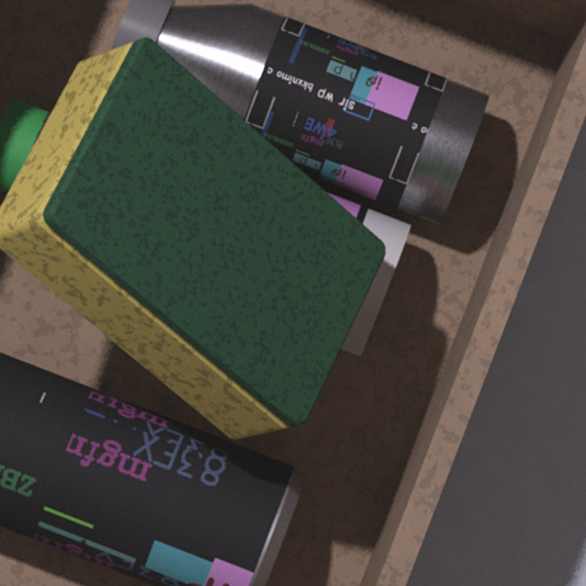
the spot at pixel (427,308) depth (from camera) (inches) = 49
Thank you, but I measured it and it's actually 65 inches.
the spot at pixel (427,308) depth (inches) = 65
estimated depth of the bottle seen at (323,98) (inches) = 63
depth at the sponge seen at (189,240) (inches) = 59
